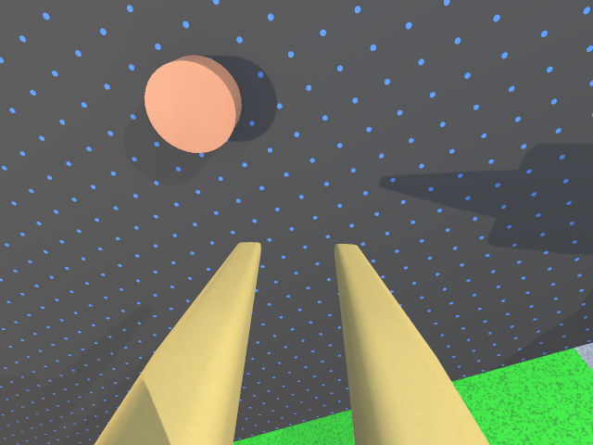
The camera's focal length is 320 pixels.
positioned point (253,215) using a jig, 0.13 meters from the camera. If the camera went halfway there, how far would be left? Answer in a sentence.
It works out to 0.065 meters.

